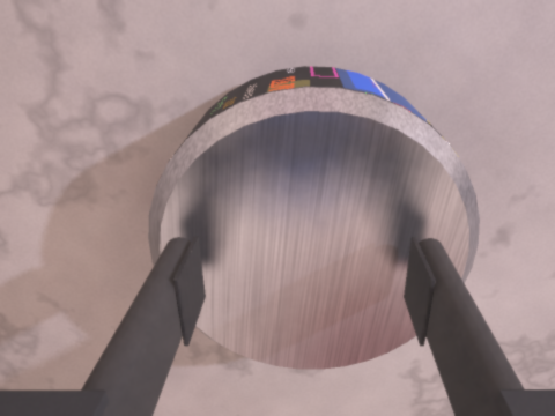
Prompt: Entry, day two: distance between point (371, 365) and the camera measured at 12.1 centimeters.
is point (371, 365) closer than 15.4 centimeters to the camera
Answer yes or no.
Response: Yes

